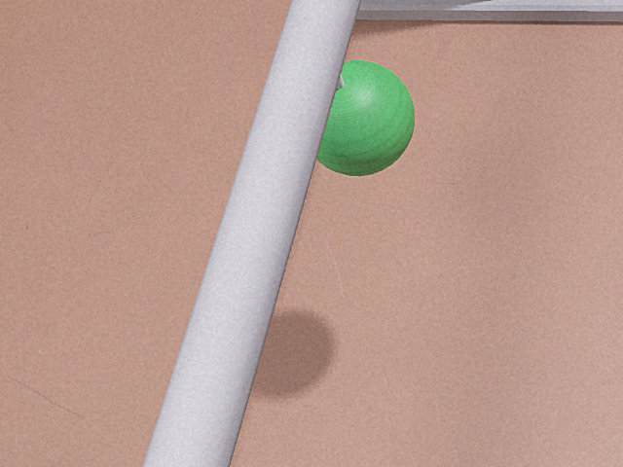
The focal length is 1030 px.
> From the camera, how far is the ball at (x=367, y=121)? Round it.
Around 0.34 m.
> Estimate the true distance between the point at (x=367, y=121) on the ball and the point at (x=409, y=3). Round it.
Around 0.24 m.
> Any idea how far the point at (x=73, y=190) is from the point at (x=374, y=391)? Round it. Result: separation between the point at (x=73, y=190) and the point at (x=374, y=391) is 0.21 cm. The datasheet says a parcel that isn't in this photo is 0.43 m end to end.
That 0.21 cm doesn't fit this picture. I'd estimate 0.21 m.
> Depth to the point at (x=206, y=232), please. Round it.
Around 0.53 m.
